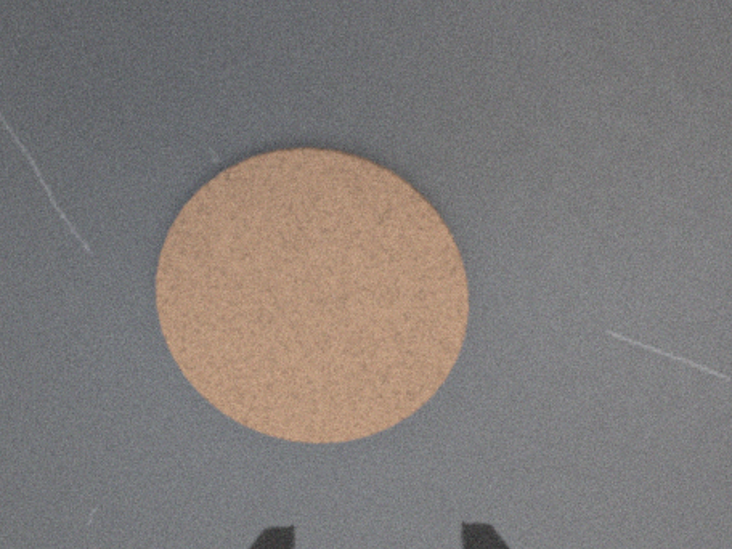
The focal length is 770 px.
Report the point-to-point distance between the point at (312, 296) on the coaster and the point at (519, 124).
around 0.074 m
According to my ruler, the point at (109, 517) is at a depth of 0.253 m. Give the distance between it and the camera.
0.253 m
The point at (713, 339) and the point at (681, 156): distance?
around 0.056 m
